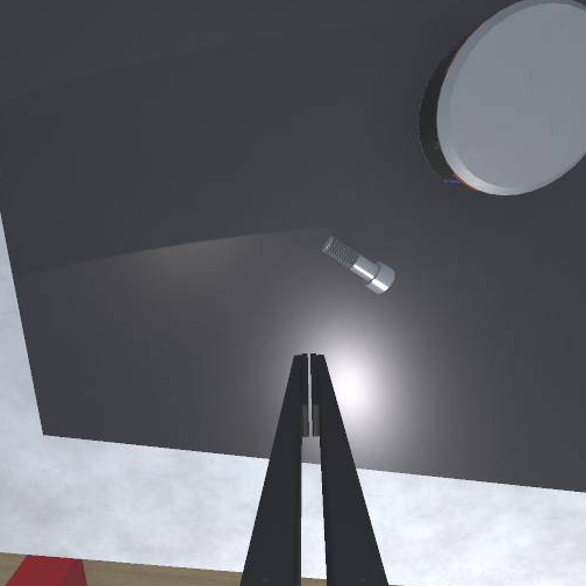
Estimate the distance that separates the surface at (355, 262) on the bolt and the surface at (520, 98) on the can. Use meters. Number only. 0.113
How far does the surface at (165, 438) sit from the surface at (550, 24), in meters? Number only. 0.36
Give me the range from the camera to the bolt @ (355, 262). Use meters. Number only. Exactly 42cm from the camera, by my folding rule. 0.42
